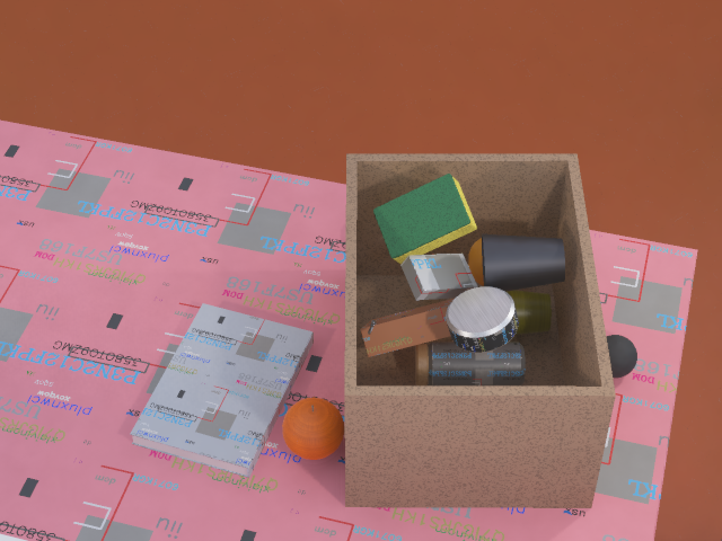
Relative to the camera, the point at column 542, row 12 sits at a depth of 3.61 m.
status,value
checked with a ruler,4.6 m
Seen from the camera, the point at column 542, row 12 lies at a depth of 4.6 m.
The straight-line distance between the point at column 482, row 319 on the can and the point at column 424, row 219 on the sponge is 0.19 m.
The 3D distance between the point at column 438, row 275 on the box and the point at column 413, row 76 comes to 2.19 m.
